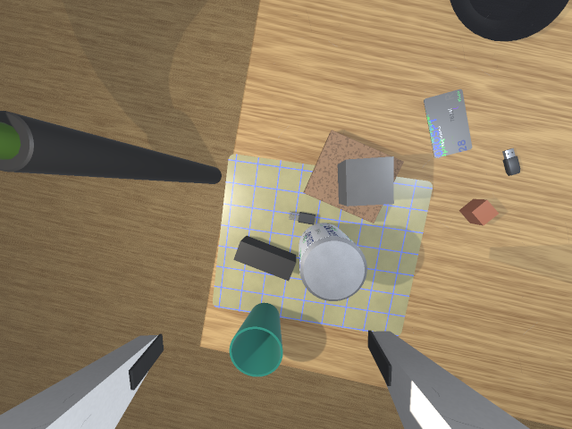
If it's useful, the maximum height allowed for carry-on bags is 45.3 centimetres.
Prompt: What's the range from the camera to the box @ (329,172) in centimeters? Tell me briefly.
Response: About 32.3 cm from the camera.

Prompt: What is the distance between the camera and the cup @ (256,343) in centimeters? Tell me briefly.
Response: It's roughly 34.8 cm from the lens.

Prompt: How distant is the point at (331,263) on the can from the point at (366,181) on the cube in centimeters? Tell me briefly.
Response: Around 10.3 cm.

